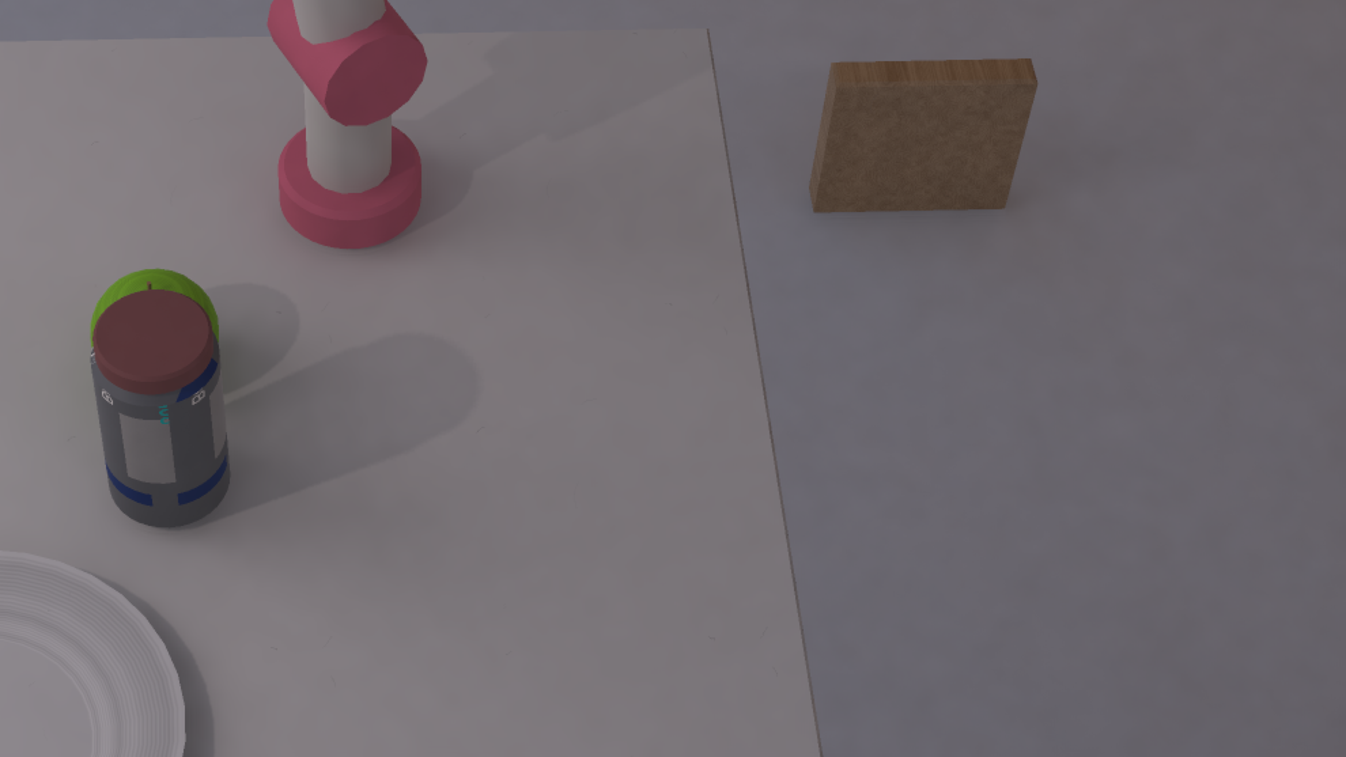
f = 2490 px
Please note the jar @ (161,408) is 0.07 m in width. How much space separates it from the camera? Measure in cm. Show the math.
Physical size = 7.0 cm (as stated)
Opposite edges: (98, 416), (223, 400)
Size in the image = √((223 − 98)² + (416 − 400)²) = 126 px
Distance = focal length × physical size ÷ size in the image = 2490 × 7.0 ÷ 126 = 138.3 cm
